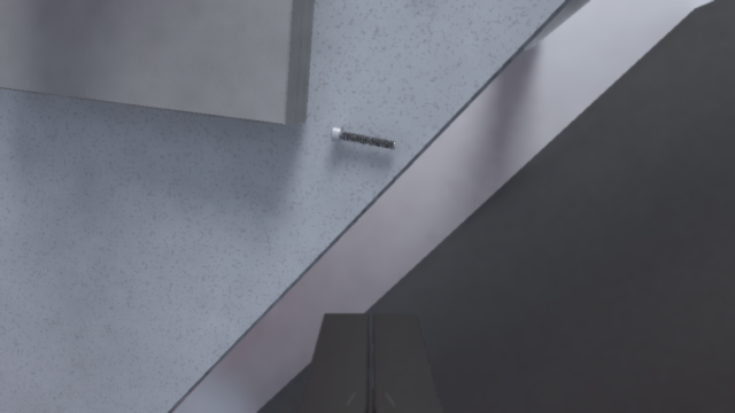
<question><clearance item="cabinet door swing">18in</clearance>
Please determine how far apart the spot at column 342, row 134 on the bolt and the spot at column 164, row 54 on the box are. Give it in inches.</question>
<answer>~3.8in.</answer>
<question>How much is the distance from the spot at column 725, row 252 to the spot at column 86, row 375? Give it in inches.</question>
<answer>~18.9in.</answer>
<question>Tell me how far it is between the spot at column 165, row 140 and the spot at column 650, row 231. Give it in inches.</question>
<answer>~17.2in.</answer>
